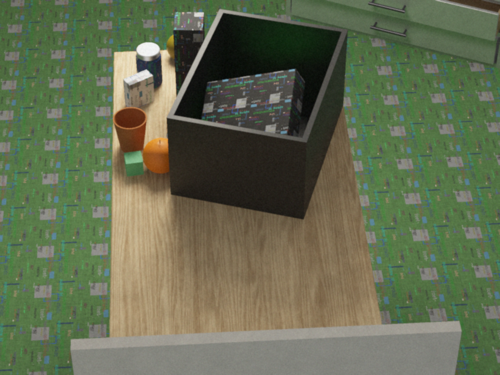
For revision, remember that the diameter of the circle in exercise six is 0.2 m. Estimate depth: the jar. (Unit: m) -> 3.21
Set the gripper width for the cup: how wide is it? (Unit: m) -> 0.07
